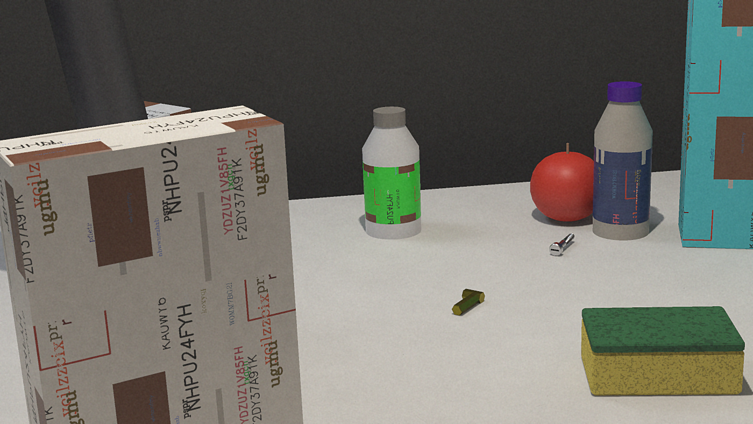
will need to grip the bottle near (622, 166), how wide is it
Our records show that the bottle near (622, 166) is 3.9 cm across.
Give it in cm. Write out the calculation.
Physical span ≈ 3.9 cm (given)
No estimate is needed, so the answer is 3.9 cm.
